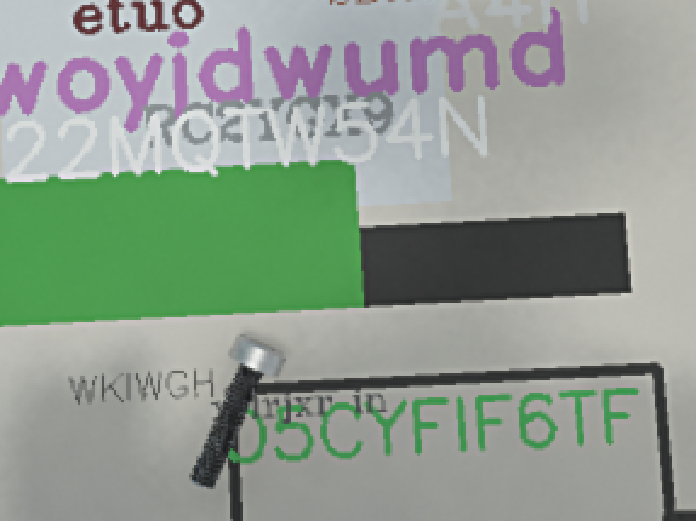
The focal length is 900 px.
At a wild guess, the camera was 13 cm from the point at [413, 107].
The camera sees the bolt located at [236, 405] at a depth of 25 cm.
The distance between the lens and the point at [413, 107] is 26 cm.
